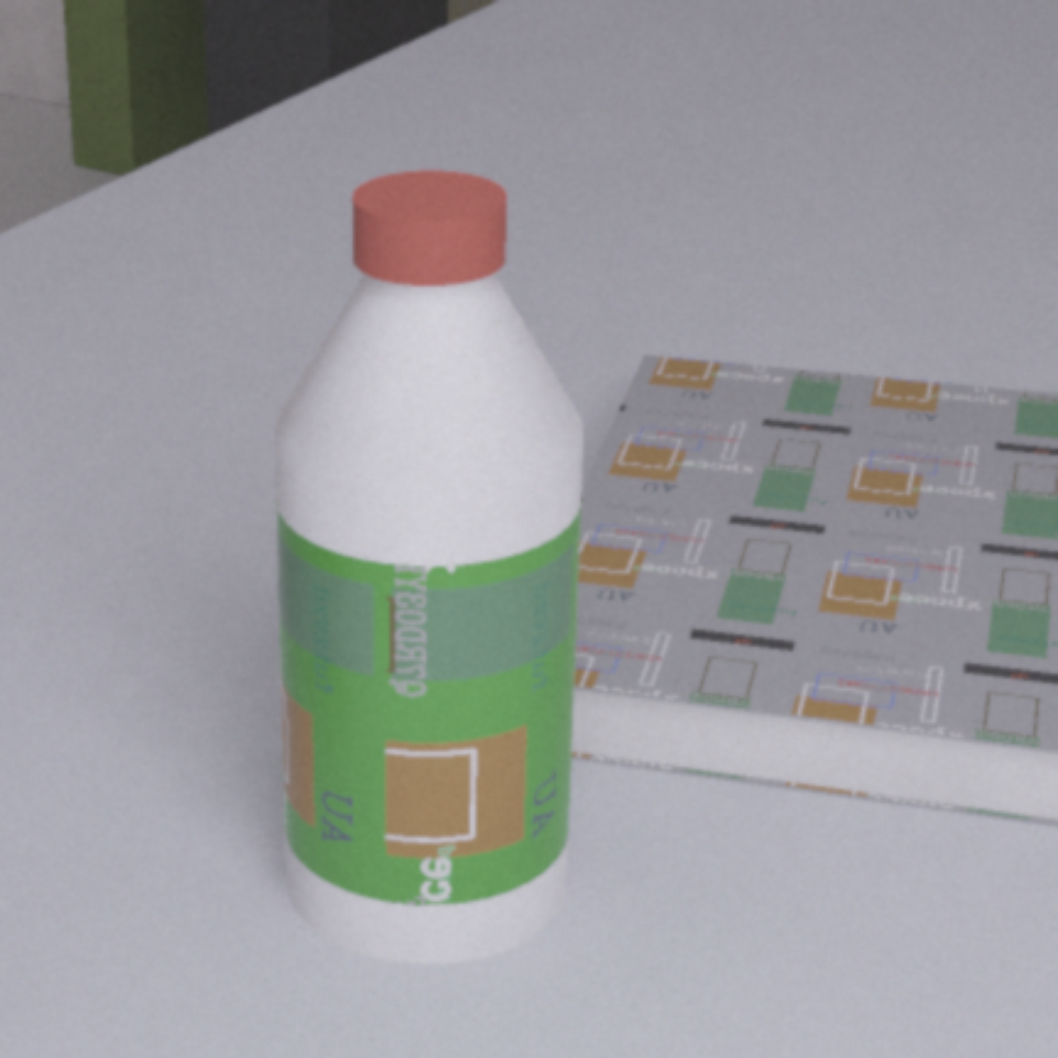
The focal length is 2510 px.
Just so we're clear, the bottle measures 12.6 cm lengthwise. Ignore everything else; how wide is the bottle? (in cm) 4.6
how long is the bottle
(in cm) 12.6
